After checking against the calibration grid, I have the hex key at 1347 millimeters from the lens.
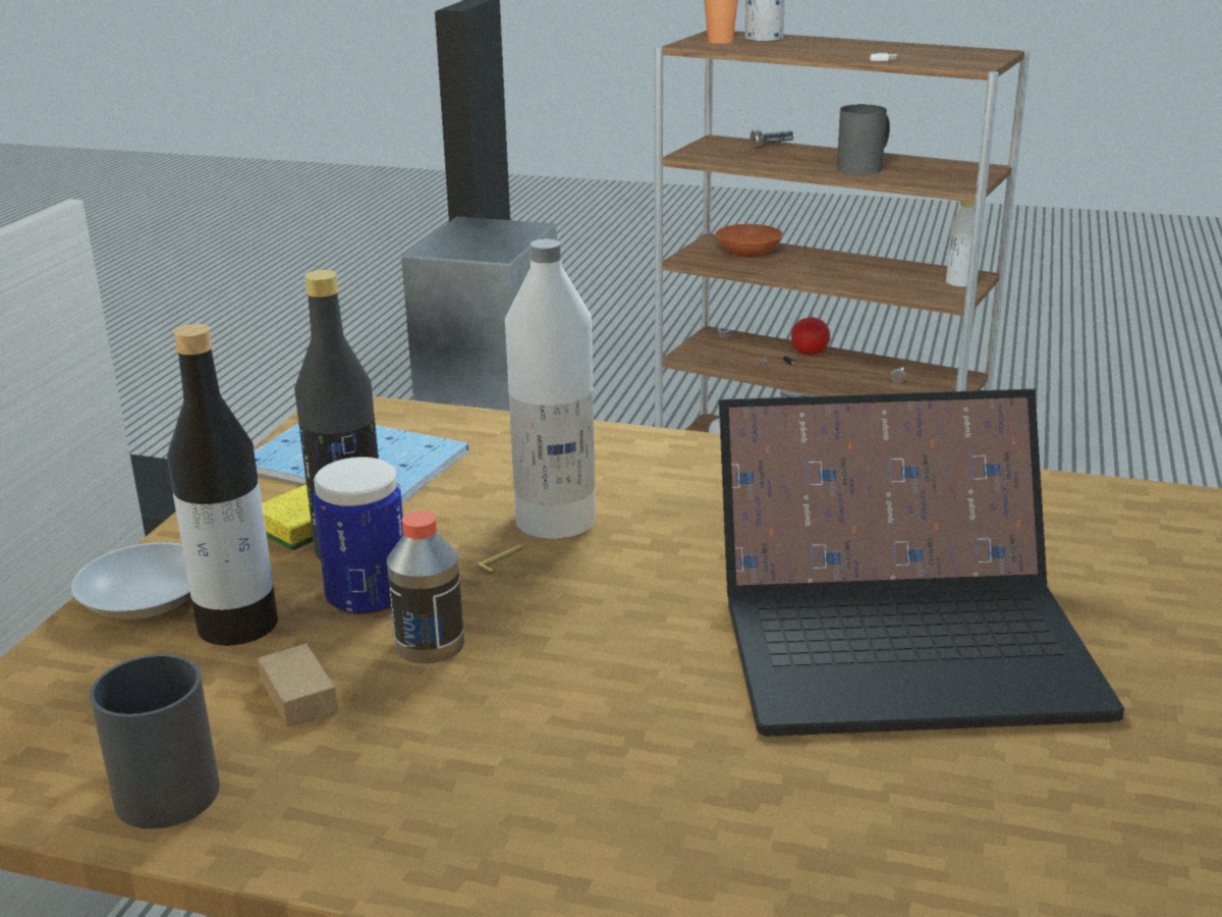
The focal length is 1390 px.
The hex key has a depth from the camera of 1347 millimeters.
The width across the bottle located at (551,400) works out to 80 millimeters.
